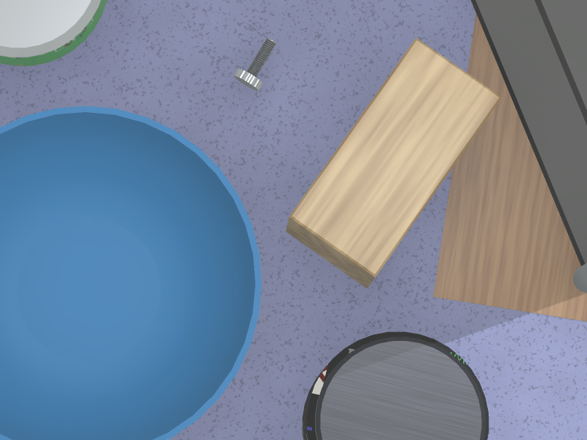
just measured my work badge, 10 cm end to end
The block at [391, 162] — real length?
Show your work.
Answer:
Distance from the camera ≈ 120.8 cm
Endpoints: (324, 258), (458, 67)
Apparent size = sqrt((458 - 324)^2 + (258 - 67)^2) = 233 px
Focal length ≈ 2550 px
Actual size = distance from the camera * apparent size / focal length = 120.8 * 233 / 2550 = 11.0 cm
